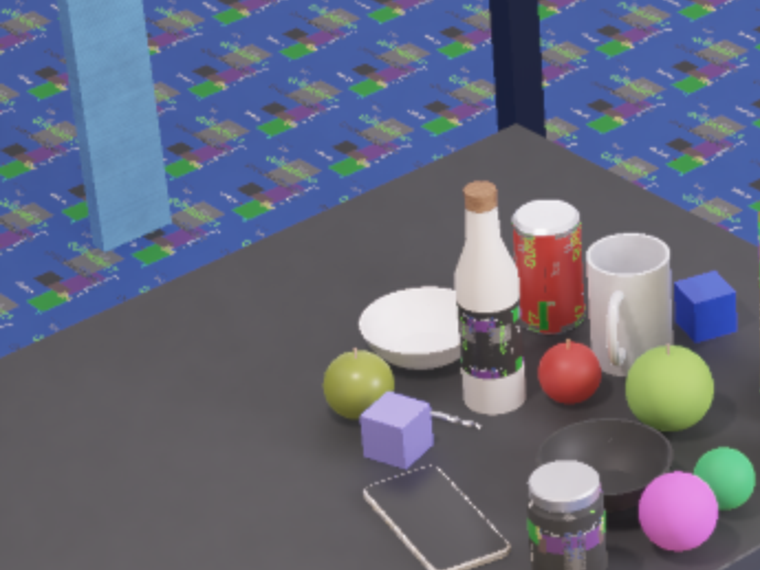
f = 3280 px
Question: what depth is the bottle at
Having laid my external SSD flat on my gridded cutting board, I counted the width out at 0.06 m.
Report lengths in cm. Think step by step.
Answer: True size ≈ 5.8 cm
Edges: (456, 299), (517, 295)
Size in the image = √((517 − 456)² + (299 − 295)²) = 61 px
Depth = focal length × true size ÷ size in the image = 3280 × 5.8 ÷ 61 = 311.9 cm
